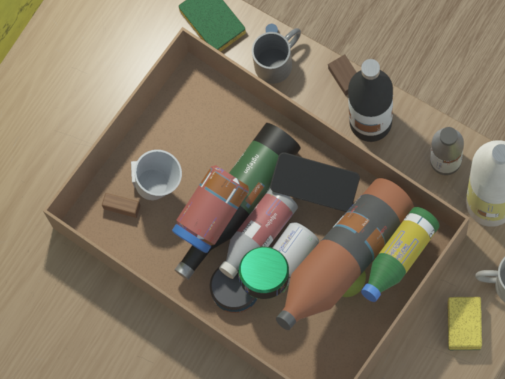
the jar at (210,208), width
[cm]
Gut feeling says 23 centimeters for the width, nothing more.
I'd put it at 8 centimeters.
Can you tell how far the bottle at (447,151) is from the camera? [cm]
Its depth is about 363 centimeters.
